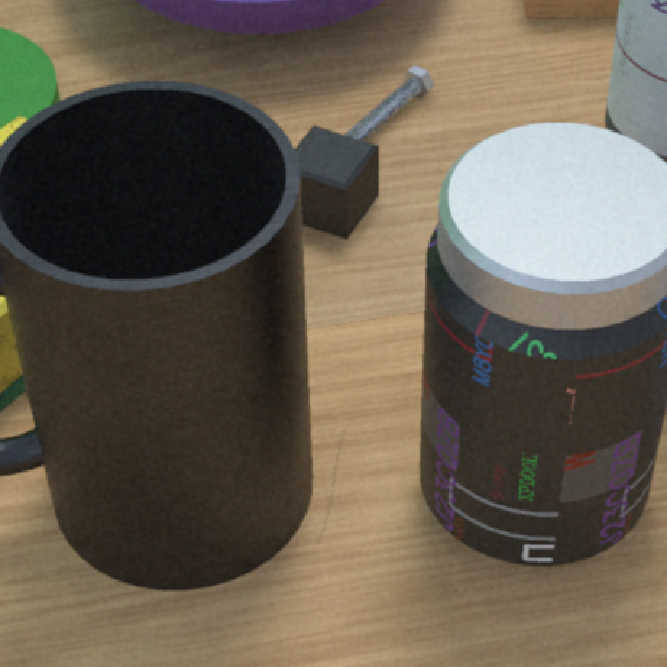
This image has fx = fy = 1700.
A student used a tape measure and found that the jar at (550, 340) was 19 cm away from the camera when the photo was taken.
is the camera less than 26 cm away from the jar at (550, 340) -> yes
